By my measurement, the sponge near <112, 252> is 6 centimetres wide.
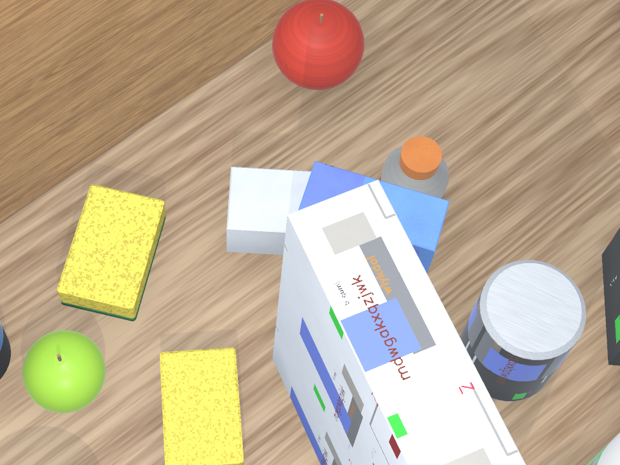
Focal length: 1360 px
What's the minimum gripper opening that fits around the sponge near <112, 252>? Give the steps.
Actual span ≈ 6.0 cm (given)
Answer: 6.0 cm
